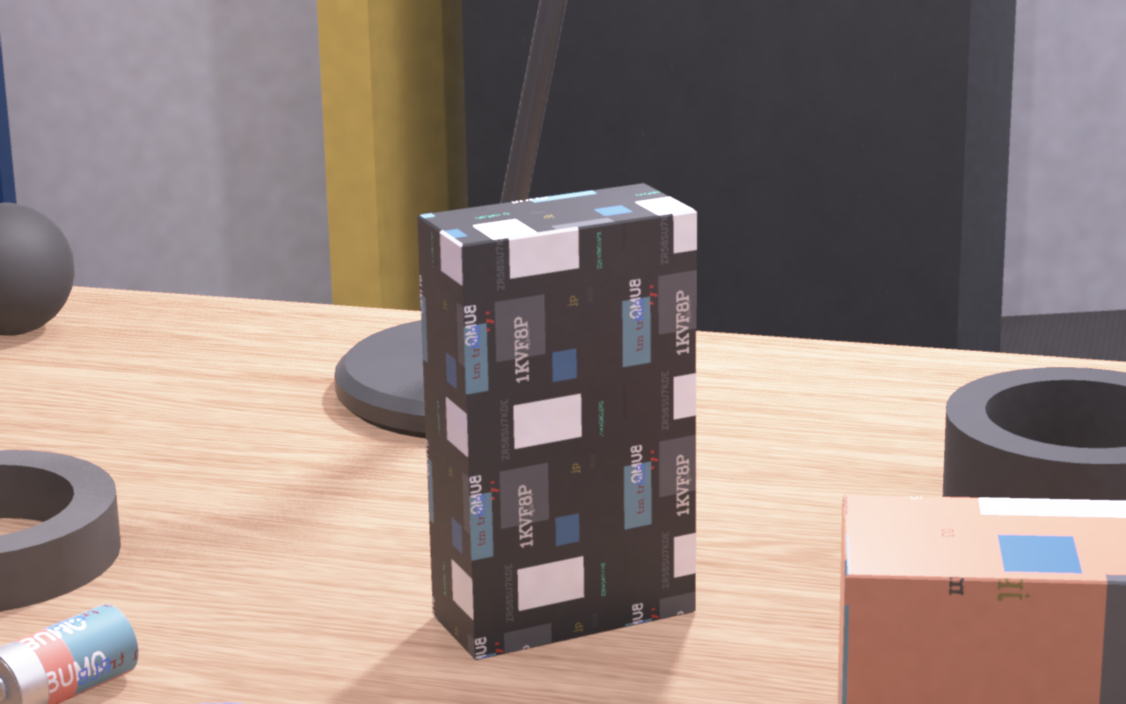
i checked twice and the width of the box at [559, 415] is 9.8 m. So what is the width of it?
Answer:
Roughly 9.8 cm. The 9.8 m figure must have the wrong number or unit.
